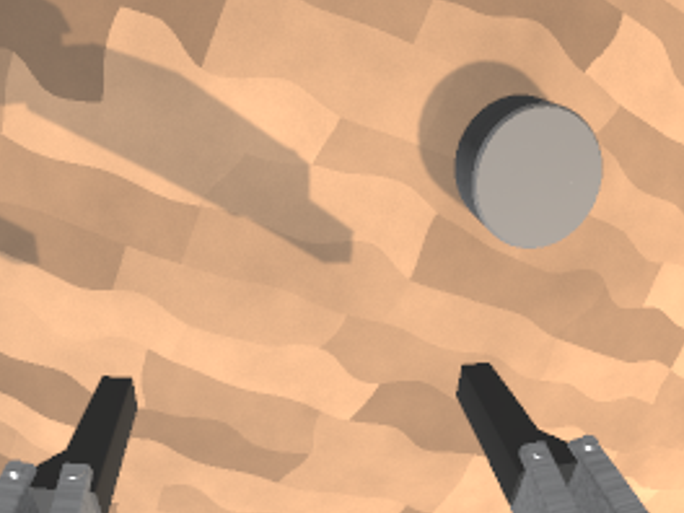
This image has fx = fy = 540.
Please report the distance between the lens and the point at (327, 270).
0.194 meters.
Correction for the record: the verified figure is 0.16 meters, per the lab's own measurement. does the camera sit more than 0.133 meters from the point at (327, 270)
Yes.
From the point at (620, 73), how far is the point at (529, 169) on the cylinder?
0.049 meters.
